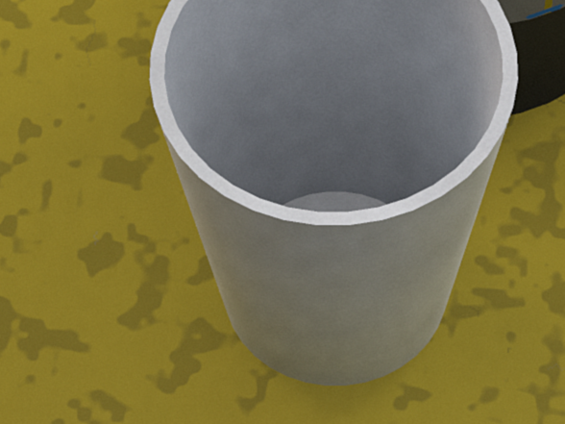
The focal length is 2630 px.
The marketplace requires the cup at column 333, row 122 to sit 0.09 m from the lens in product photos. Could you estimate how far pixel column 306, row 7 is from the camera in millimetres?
570
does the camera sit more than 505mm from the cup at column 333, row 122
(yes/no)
yes
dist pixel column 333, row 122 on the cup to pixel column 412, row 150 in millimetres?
19
